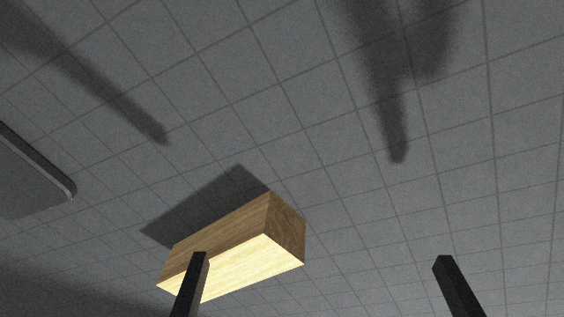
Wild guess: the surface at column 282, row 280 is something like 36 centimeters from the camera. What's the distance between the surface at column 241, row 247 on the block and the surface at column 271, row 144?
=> approximately 5.6 centimeters
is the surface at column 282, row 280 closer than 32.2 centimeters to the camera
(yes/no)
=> yes
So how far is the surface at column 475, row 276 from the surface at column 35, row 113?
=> approximately 28 centimeters
